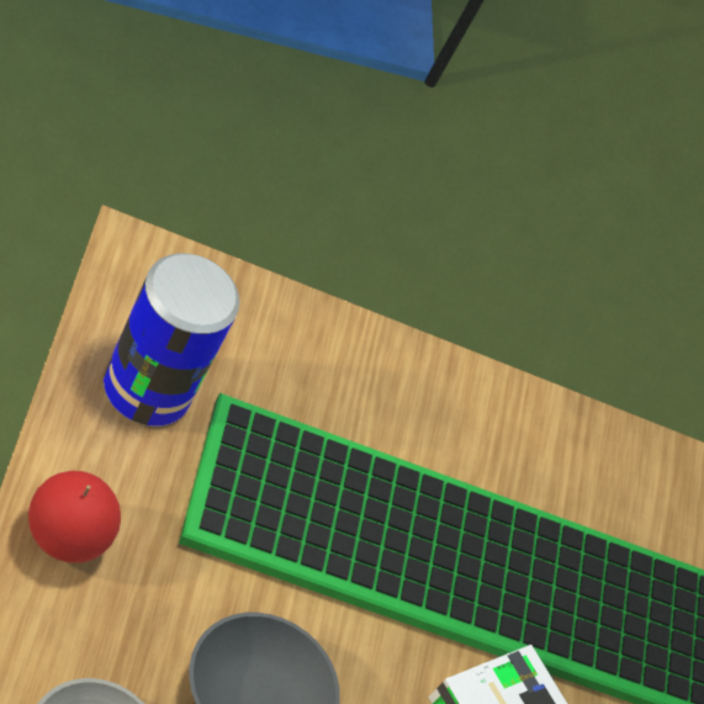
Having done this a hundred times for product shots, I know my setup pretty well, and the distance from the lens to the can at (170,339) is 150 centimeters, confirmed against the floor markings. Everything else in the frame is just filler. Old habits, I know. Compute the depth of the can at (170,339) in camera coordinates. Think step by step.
Distance ~ 150.0 cm (as stated)
There's nothing to calculate: the depth is 150.0 cm.
